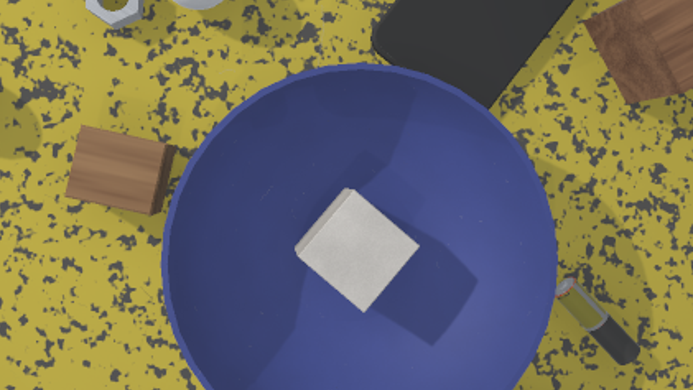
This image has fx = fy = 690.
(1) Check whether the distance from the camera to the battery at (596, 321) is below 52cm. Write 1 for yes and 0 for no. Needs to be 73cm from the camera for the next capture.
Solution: 1
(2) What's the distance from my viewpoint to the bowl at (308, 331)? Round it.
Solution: Around 36cm.
